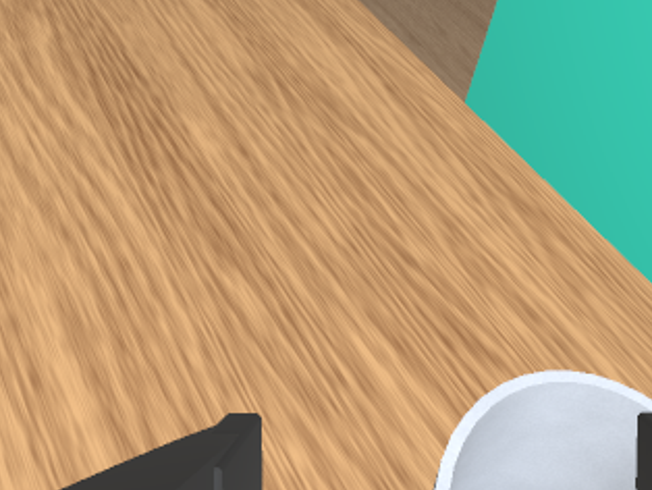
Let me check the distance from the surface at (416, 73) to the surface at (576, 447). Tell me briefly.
Just about 26.7 centimeters.

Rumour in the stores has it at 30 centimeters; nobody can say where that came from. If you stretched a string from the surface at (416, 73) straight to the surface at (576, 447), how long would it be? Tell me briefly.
Just about 26.7 centimeters.

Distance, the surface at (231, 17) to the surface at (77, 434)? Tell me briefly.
The distance is about 27.1 centimeters.

